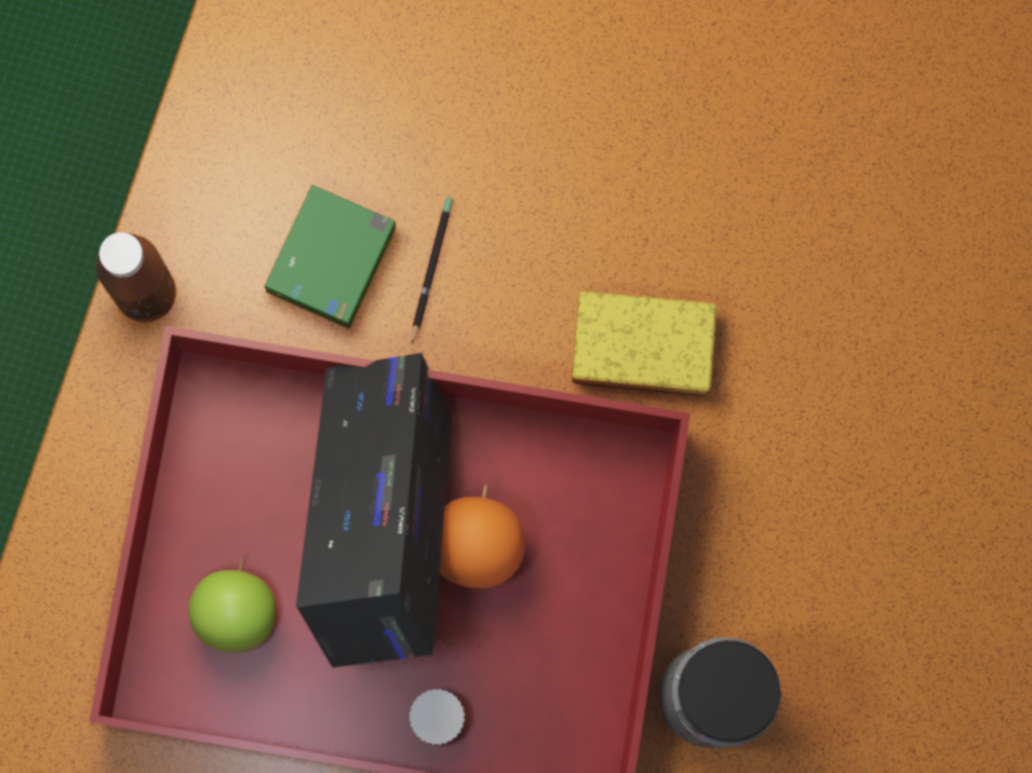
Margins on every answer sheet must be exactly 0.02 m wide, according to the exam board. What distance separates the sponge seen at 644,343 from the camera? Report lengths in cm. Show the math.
Real size ~ 10.7 cm
Edges: (575, 337), (712, 349)
Apparent size = sqrt((712 - 575)**2 + (349 - 337)**2) = 138 px
Focal length ~ 2360 px
Distance from the camera = focal length * real size / apparent size = 2360 * 10.7 / 138 = 183.0 cm
